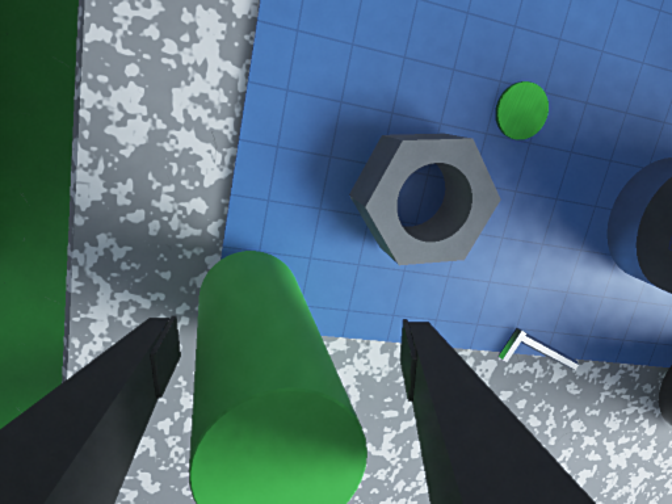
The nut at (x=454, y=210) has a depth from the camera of 174 millimetres.
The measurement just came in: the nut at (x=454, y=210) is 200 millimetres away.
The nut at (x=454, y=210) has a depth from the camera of 200 millimetres.
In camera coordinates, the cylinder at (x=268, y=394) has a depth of 106 millimetres.
